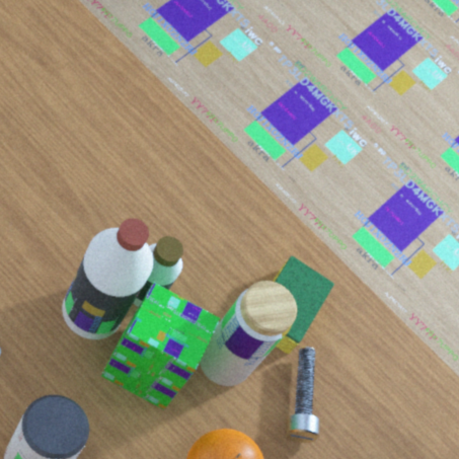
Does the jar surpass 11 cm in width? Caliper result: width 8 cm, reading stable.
nope
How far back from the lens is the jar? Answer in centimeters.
167 cm
